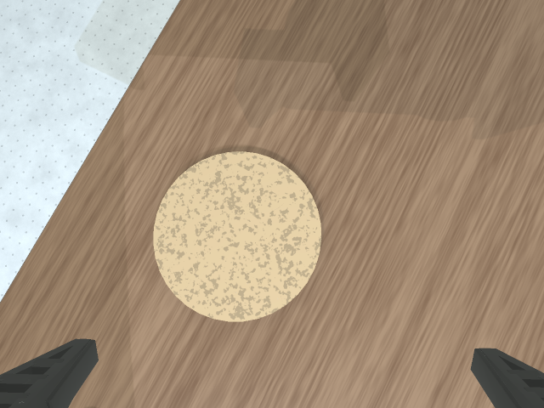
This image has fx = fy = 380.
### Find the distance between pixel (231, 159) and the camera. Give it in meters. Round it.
0.21 metres.

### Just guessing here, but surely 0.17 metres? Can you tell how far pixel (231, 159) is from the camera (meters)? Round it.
0.21 metres.

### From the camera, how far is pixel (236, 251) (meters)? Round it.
0.2 metres.

